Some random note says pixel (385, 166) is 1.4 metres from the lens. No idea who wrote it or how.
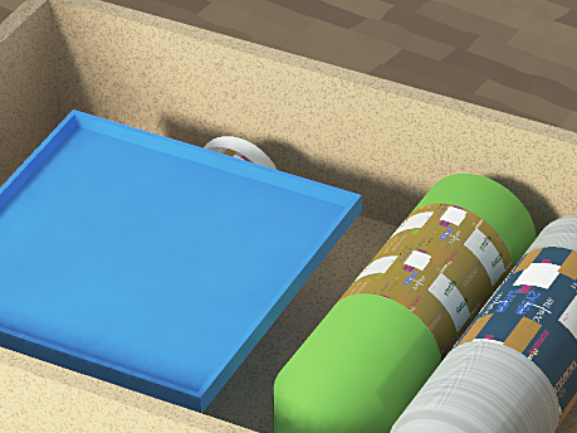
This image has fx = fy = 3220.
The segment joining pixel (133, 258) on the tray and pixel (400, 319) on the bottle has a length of 0.2 metres.
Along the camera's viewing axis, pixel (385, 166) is 2.34 metres out.
